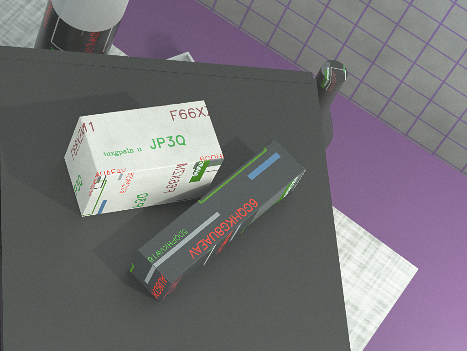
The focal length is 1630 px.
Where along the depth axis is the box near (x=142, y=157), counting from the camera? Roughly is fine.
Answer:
1.5 m.
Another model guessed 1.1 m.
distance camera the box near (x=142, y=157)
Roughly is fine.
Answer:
1.5 m.
